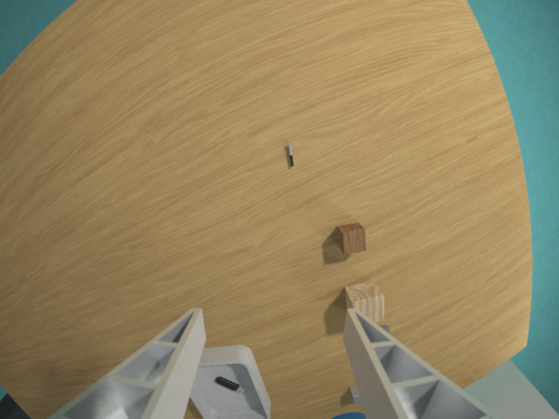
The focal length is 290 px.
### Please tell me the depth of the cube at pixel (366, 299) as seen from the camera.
32.6 cm

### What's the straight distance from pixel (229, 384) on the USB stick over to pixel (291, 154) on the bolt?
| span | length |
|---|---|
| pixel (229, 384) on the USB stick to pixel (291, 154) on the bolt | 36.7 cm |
36.7 cm

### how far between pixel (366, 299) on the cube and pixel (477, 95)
31.5 cm

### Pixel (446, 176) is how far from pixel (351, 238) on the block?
15.9 cm

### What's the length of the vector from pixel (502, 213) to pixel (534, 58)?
137.8 cm

